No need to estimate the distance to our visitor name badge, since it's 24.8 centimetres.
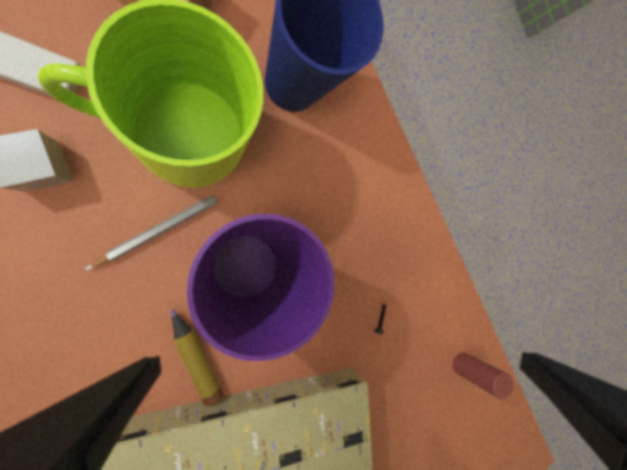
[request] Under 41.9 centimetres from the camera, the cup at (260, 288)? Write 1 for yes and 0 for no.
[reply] 1
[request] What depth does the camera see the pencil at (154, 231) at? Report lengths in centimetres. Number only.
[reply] 26.7
